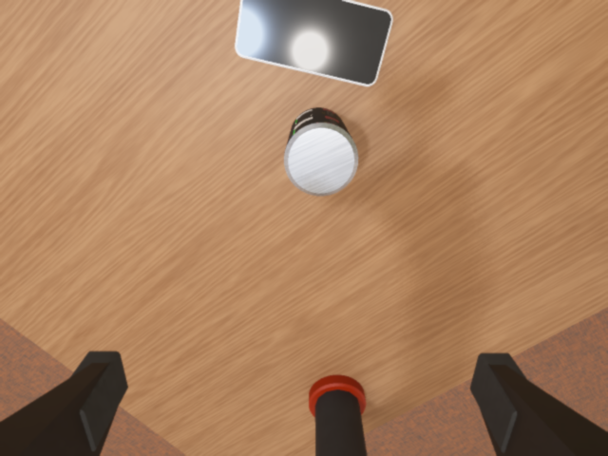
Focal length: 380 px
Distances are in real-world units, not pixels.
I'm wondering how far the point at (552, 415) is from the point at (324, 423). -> 51.2 centimeters
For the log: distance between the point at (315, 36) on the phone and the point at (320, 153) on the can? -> 14.9 centimeters
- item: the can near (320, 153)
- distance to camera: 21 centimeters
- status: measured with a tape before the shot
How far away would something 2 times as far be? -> 42 centimeters
